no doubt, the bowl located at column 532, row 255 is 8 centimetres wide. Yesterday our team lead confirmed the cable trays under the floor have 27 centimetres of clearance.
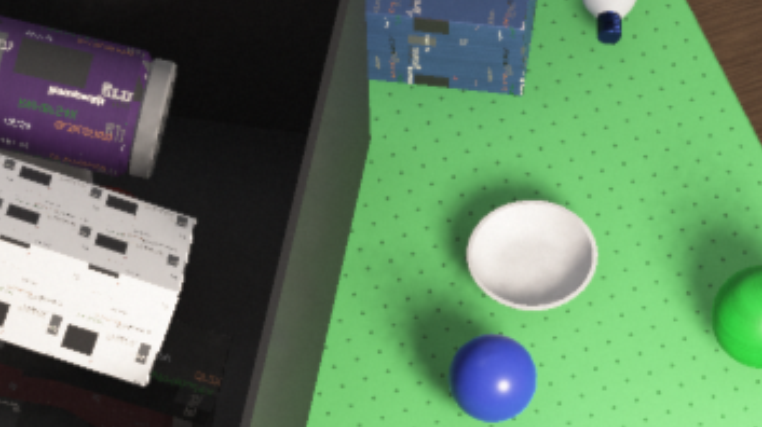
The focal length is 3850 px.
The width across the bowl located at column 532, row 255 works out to 8 centimetres.
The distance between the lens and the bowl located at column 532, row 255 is 239 centimetres.
